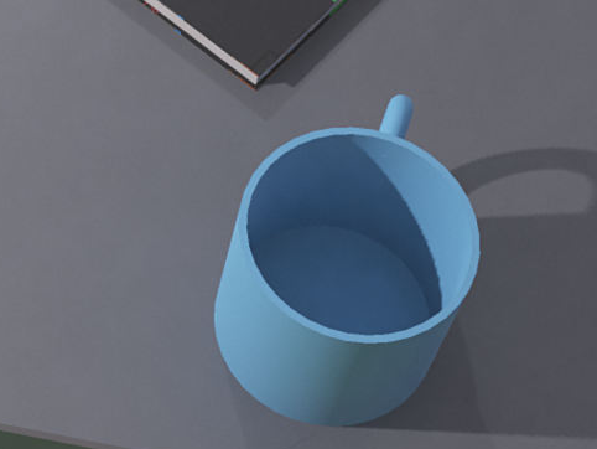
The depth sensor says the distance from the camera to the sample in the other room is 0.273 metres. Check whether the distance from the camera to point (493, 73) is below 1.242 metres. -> Yes.
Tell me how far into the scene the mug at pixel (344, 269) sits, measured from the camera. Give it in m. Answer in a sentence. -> The camera sees the mug at pixel (344, 269) at a depth of 0.776 metres.
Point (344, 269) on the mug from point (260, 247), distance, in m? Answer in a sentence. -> From point (344, 269) on the mug to point (260, 247) it is 0.035 metres.
